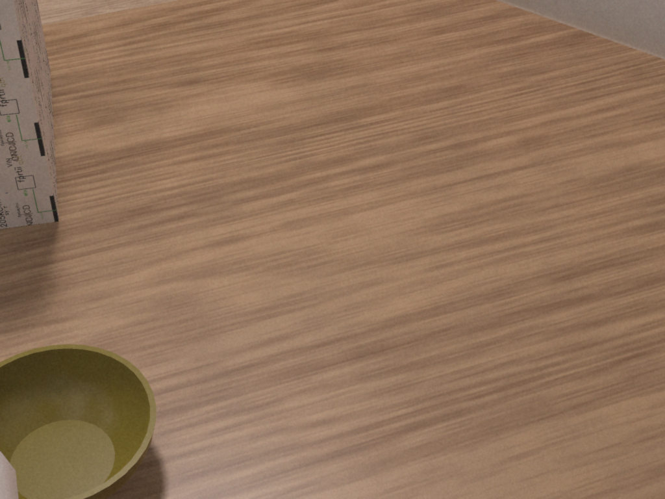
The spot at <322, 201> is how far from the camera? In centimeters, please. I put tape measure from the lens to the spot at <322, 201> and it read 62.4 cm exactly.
62.4 cm
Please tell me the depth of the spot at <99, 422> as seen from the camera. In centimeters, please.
50.3 cm
